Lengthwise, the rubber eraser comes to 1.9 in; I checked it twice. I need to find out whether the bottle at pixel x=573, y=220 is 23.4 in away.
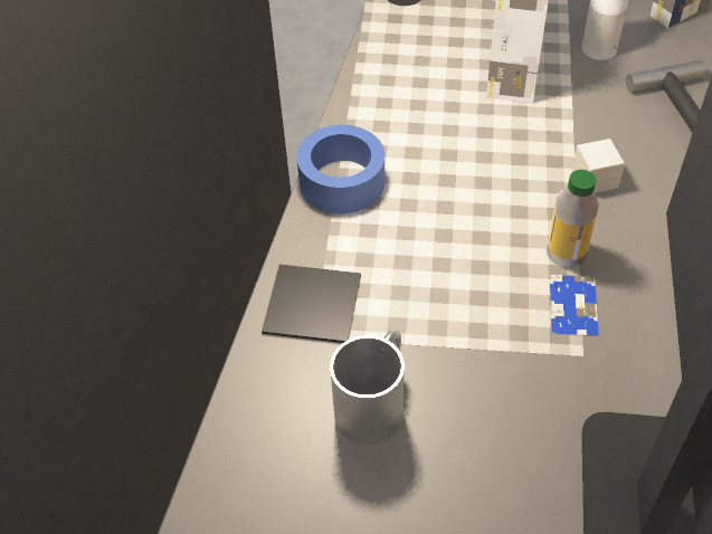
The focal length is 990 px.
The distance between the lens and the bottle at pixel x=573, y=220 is 44.2 in.
